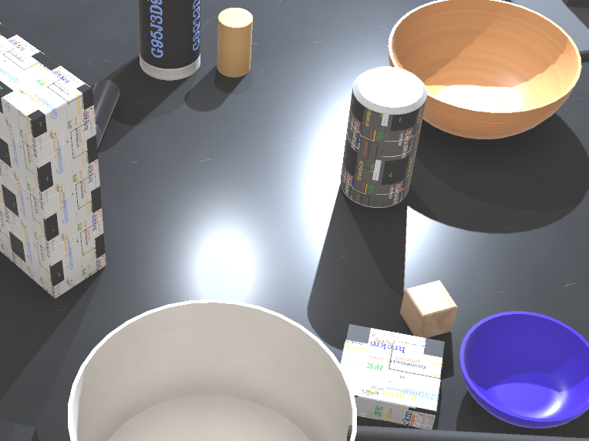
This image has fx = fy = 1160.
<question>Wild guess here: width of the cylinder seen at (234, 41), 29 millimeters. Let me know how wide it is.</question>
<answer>34 millimeters or so.</answer>
